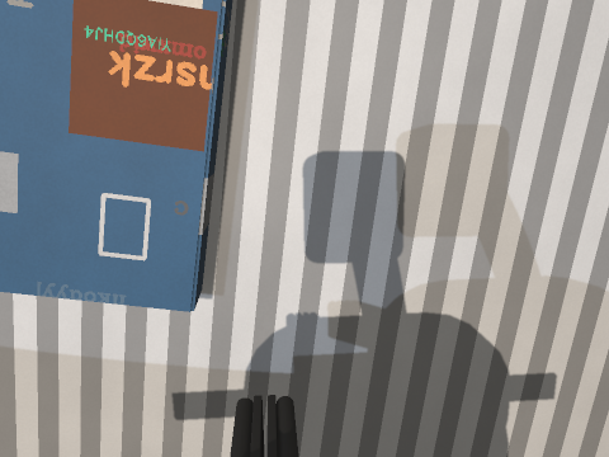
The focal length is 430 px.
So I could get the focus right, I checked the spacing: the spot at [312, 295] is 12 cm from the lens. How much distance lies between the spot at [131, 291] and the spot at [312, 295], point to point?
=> 4.8 cm
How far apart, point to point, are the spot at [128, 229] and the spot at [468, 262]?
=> 9.1 cm
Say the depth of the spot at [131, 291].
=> 9.8 cm
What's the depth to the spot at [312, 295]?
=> 12 cm
